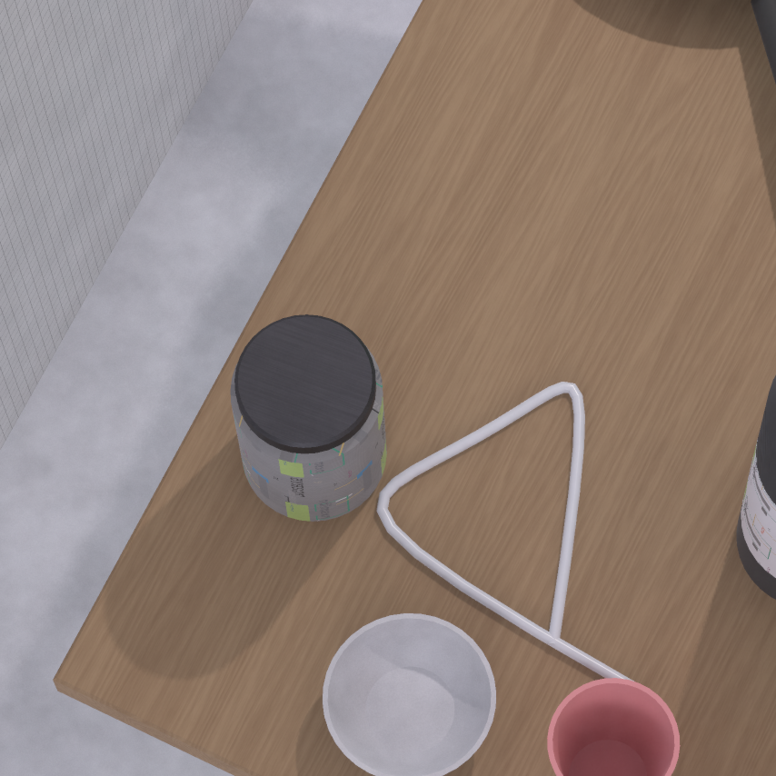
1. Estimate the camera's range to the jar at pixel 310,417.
Roughly 2.02m.
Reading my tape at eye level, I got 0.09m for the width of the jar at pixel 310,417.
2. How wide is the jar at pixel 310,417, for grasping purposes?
0.09m wide.
